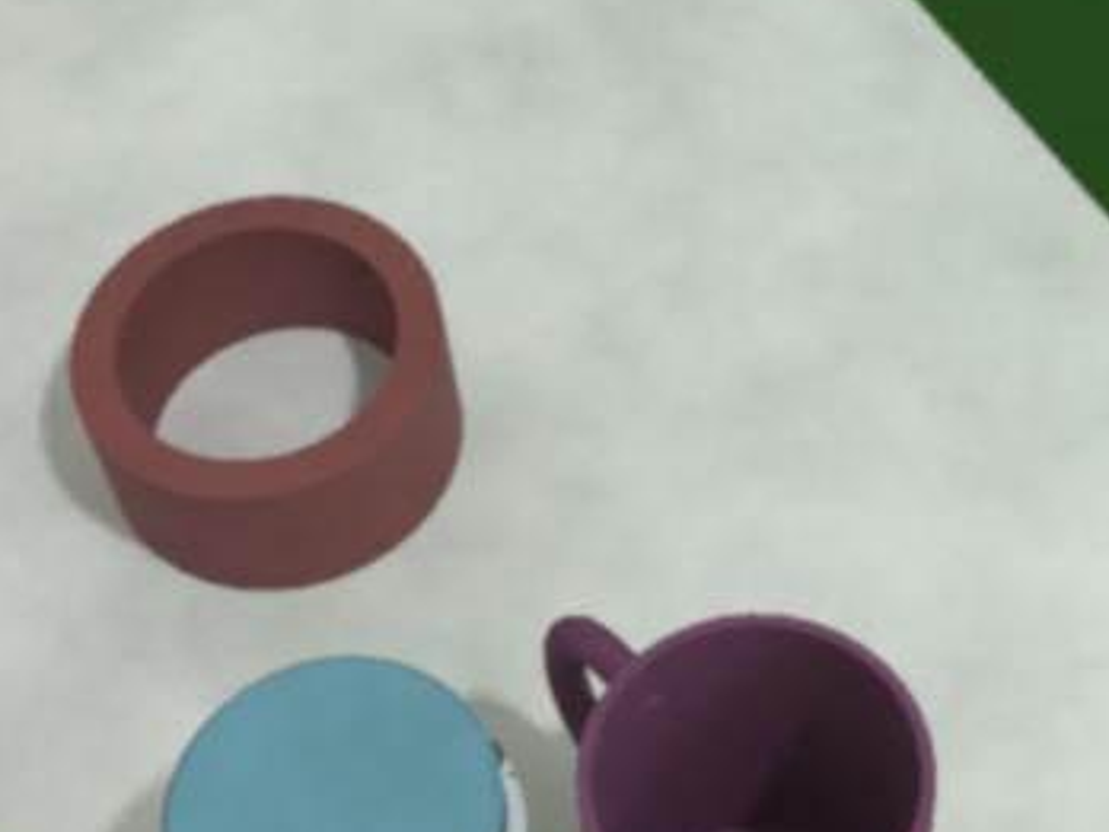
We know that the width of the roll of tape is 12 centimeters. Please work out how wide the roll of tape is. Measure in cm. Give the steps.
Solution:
Physical size = 12.0 cm (your figure)
Answer: 12.0 cm
